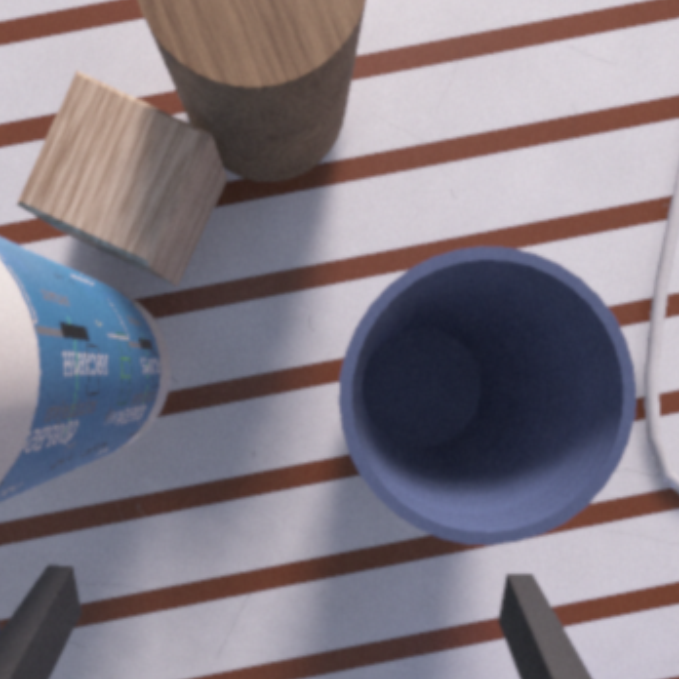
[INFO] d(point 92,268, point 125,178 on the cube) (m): 0.052
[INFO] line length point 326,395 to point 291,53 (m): 0.111
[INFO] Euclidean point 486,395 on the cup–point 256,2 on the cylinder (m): 0.137
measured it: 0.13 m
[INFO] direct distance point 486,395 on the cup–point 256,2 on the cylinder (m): 0.13
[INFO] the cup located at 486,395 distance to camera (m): 0.197
